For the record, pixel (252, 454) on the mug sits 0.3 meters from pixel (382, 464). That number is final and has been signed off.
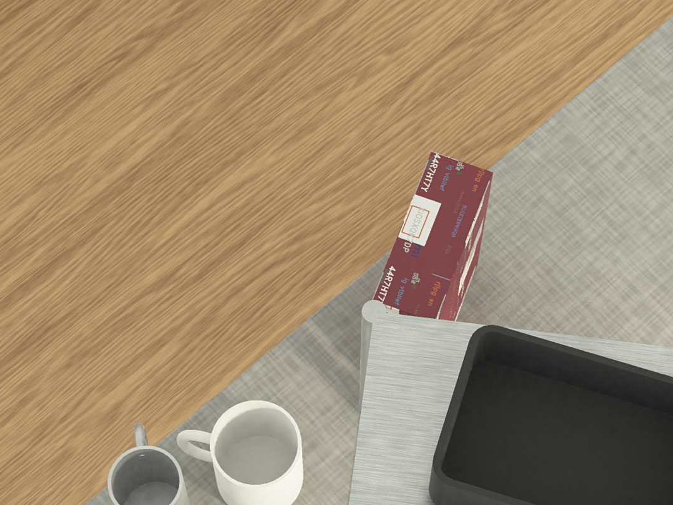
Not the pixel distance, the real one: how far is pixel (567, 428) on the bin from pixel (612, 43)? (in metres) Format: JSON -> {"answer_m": 1.45}
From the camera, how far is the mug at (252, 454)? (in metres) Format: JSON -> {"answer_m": 1.93}
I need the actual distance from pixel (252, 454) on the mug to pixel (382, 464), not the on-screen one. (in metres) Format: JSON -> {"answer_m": 0.3}
